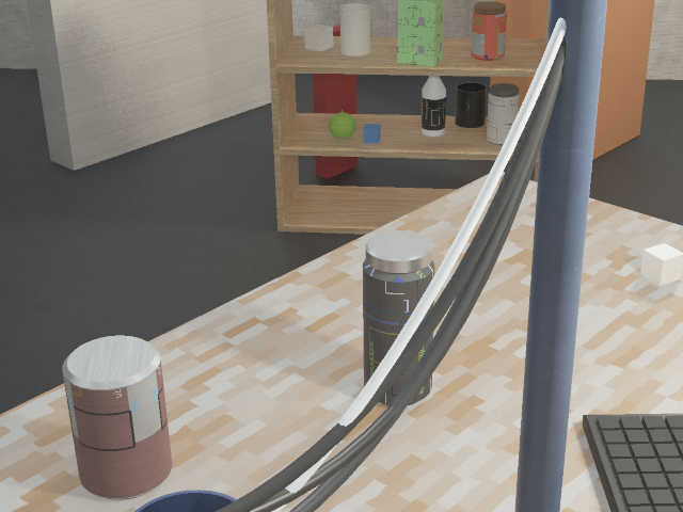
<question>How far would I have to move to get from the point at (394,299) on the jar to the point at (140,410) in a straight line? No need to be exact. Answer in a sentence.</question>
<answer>The straight-line distance between the point at (394,299) on the jar and the point at (140,410) is 23 cm.</answer>
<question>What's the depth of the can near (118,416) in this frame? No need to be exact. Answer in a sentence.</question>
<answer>The can near (118,416) has a depth from the camera of 81 cm.</answer>
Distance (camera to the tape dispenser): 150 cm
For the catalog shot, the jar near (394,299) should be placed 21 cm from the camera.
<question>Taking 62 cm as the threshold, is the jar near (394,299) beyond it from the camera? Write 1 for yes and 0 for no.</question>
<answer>1</answer>
